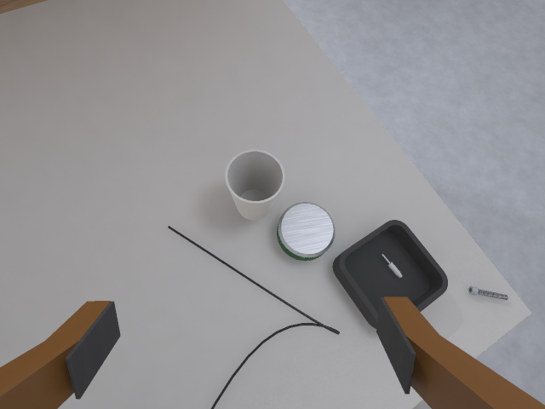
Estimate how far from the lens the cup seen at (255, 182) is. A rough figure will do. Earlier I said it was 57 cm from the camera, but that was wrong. 49 cm.
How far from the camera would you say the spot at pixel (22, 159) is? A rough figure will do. 51 cm.
